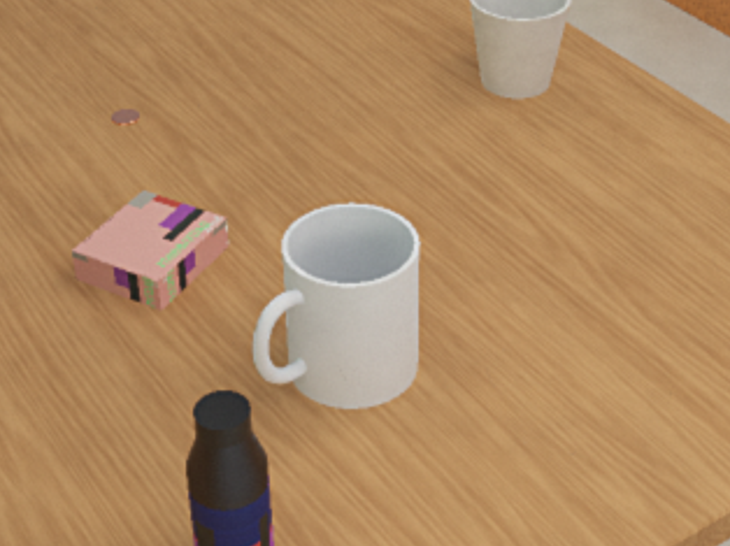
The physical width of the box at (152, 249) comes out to 0.089 m.
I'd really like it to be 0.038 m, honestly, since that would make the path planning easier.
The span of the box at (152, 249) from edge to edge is 0.089 m.
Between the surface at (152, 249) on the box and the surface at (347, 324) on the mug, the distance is 0.202 m.
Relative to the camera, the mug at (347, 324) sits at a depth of 0.9 m.
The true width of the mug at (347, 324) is 0.096 m.
